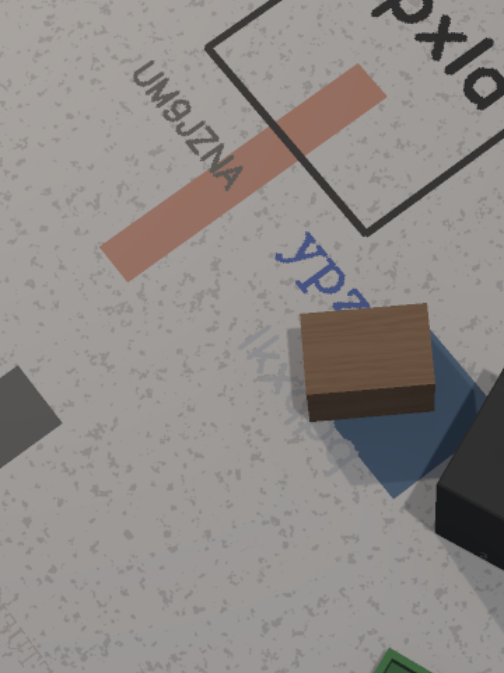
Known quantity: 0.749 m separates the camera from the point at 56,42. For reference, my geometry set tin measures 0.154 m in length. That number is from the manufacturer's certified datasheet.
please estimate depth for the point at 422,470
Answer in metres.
0.691
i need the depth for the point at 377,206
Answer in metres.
0.722
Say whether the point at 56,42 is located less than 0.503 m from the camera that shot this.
No
